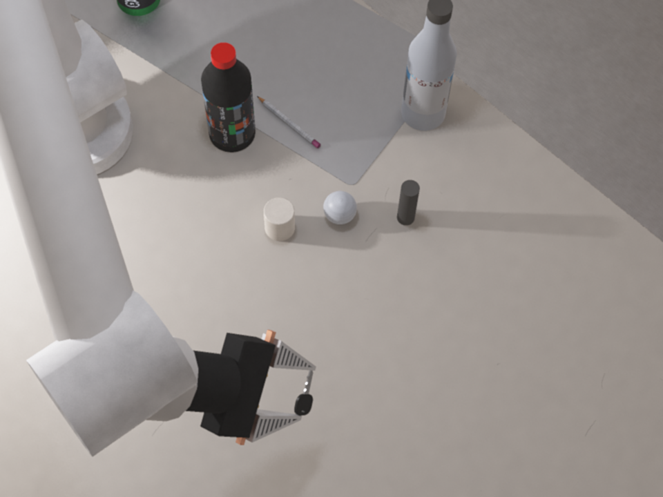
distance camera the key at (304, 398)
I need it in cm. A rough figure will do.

Approximately 131cm.

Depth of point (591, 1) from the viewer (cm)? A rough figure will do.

Approximately 258cm.

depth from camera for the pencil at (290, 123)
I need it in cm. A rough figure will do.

Approximately 158cm.

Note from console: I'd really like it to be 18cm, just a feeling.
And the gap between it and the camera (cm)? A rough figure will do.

It's 158cm away.

